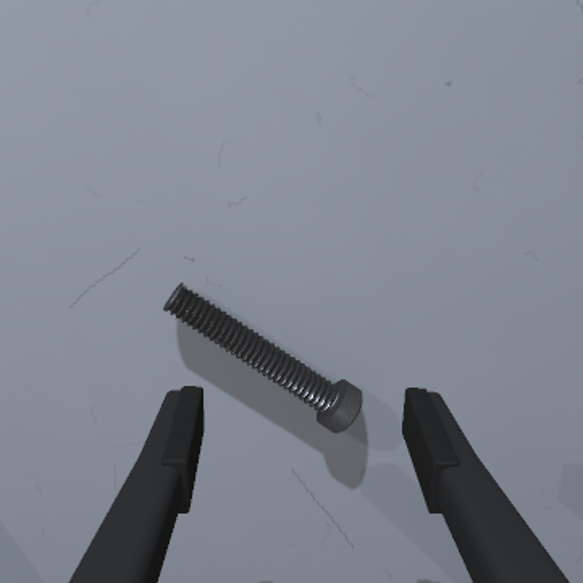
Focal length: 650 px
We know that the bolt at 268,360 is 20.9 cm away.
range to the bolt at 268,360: 20.9 cm
